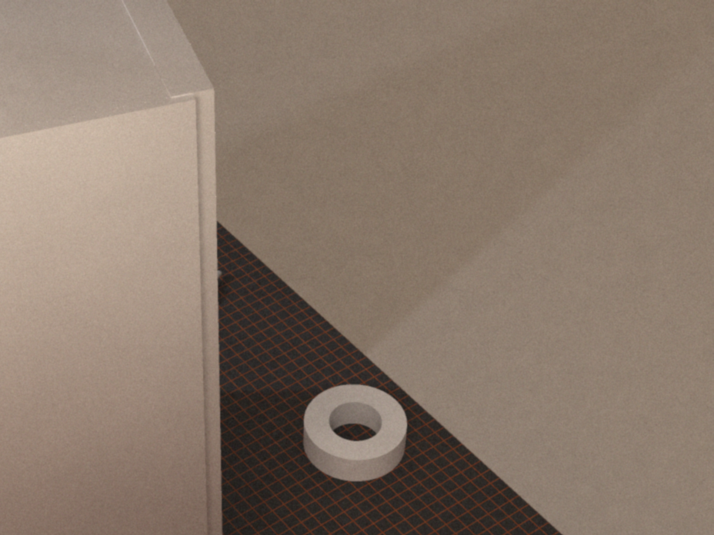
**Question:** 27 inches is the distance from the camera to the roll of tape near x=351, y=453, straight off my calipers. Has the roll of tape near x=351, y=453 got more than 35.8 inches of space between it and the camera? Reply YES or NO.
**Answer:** NO.

